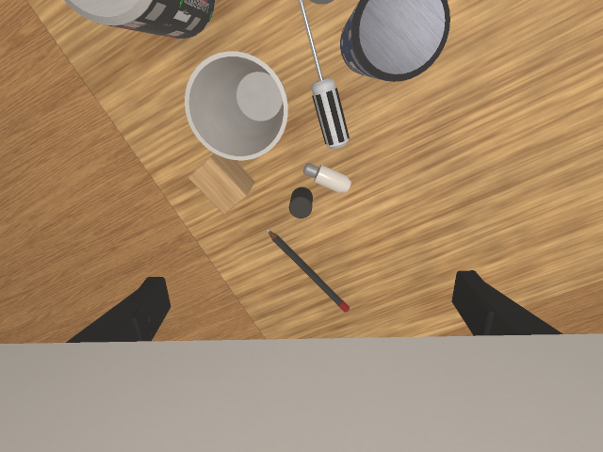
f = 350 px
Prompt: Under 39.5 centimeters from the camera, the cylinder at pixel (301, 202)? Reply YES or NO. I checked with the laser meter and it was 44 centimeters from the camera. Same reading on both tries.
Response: NO

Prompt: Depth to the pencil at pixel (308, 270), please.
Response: 51.7 centimeters

